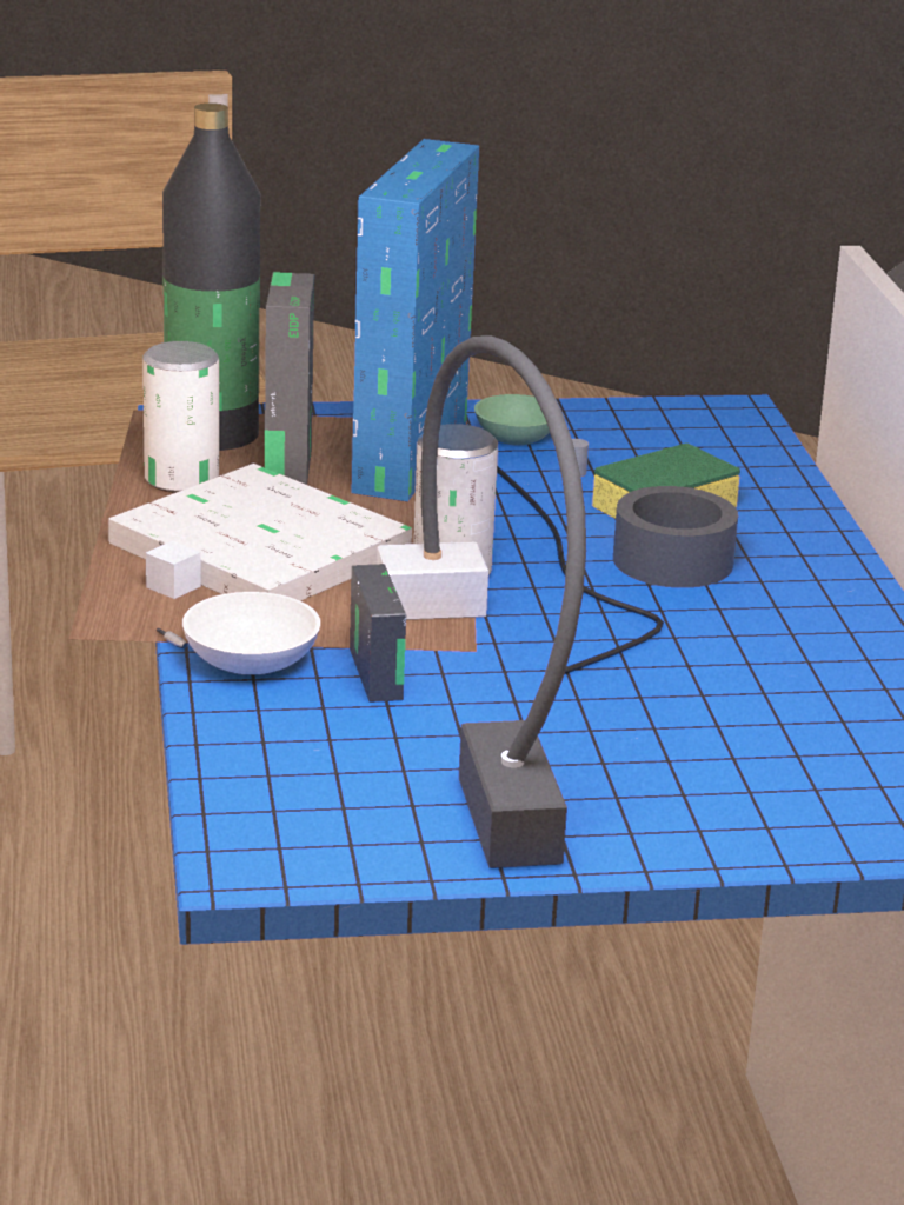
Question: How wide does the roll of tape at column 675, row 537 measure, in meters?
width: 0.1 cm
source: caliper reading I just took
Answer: Roughly 0.1 m. The 0.1 cm figure must have the wrong number or unit.

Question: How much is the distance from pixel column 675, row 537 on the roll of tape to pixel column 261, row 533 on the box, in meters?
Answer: 0.34 m

